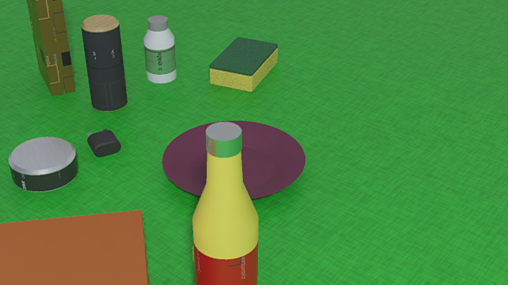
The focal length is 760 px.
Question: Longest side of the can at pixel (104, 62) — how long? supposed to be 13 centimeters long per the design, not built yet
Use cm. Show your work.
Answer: Distance ≈ 108.9 cm
Opposite edges: (98, 14), (112, 111)
Apparent span = √((112 − 98)² + (111 − 14)²) = 98 px
Physical span = distance × apparent span ÷ focal length = 108.9 × 98 ÷ 760 = 14.0 cm
